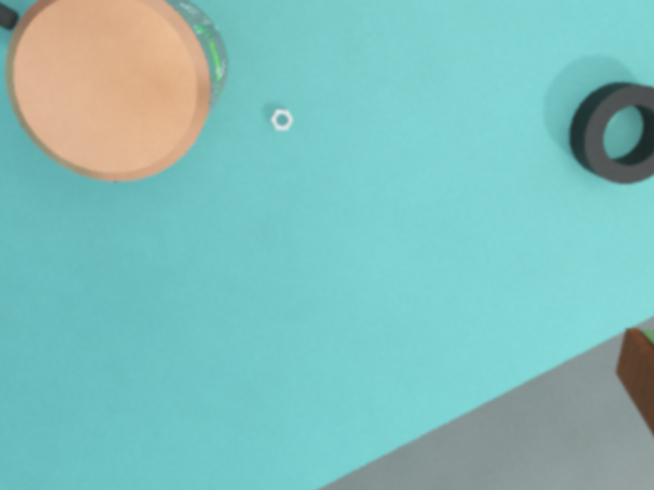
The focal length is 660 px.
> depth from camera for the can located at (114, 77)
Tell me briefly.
It's roughly 21.5 centimeters from the lens.
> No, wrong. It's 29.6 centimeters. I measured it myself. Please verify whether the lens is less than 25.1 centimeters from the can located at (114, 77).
No.
